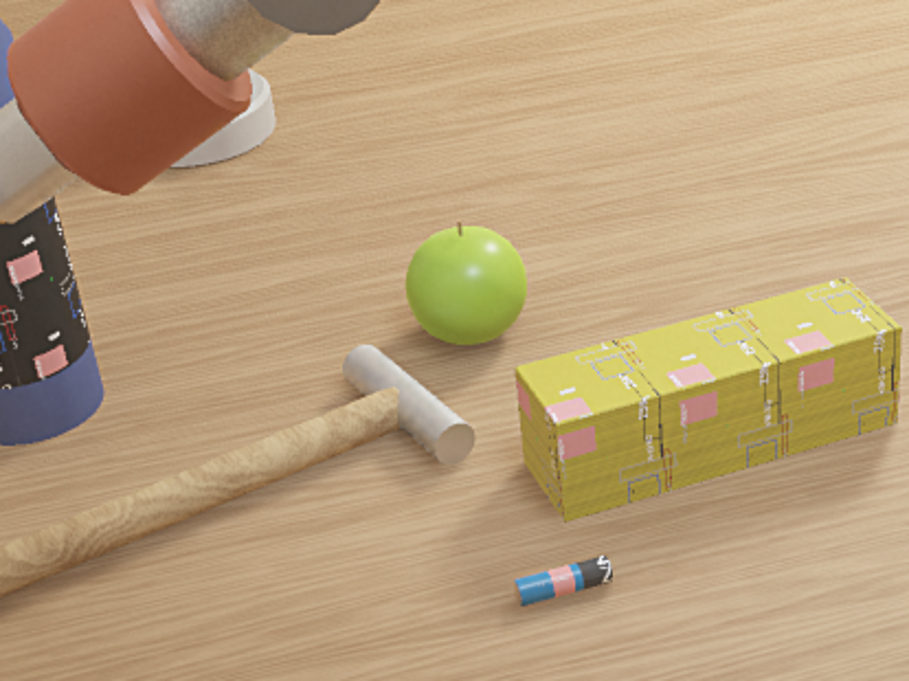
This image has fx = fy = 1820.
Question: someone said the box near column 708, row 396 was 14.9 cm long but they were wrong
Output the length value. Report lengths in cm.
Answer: approximately 21.7 cm

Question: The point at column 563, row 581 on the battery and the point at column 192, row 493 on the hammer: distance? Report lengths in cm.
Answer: approximately 22.1 cm

